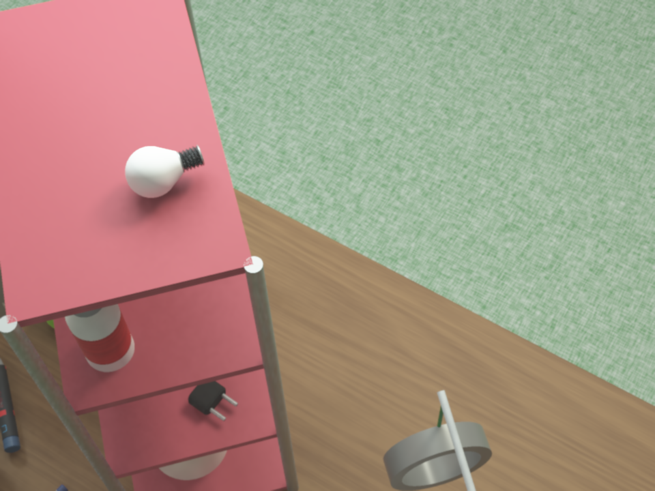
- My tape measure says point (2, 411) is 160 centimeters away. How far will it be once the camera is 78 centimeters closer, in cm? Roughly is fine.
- 82 centimeters.
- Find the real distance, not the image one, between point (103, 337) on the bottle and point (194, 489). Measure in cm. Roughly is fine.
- Approximately 53 centimeters.
